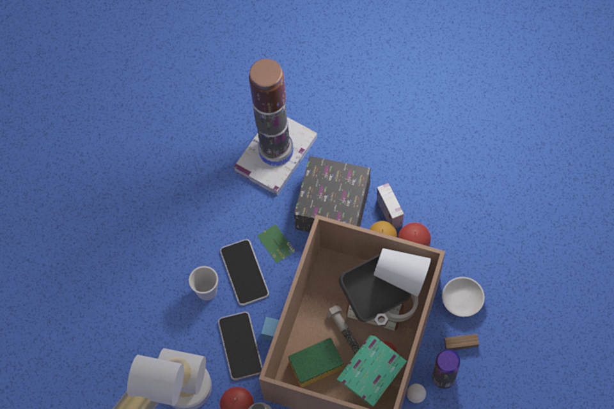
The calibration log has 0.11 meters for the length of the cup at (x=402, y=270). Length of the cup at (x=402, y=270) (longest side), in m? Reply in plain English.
0.11 meters end to end.
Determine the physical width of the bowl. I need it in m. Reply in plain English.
0.1 meters
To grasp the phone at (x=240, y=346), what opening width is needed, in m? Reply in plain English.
0.08 meters
